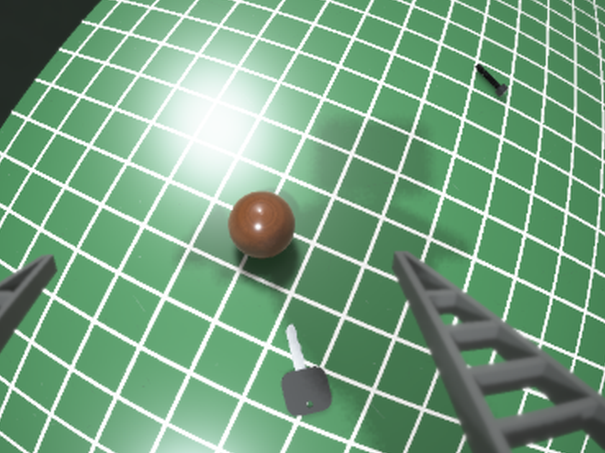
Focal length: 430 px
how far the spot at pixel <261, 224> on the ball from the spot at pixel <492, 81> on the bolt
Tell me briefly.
Just about 23.4cm.

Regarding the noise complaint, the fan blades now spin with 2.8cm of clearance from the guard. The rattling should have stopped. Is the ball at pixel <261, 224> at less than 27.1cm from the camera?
yep

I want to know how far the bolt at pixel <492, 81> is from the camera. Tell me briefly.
Estimated at 31.9cm.

